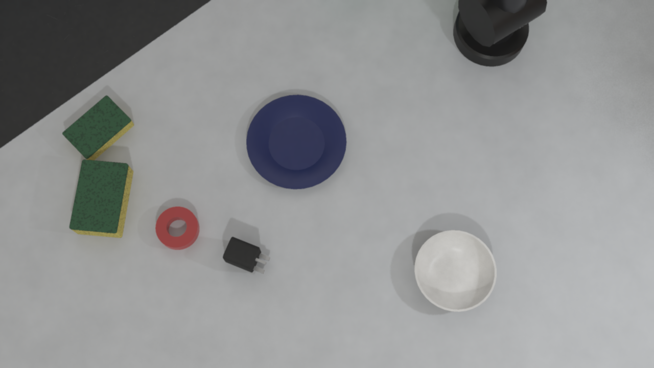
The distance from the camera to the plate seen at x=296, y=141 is 124.3 cm.
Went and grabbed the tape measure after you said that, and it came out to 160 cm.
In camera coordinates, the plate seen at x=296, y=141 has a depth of 160 cm.
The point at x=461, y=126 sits 161.7 cm from the camera.
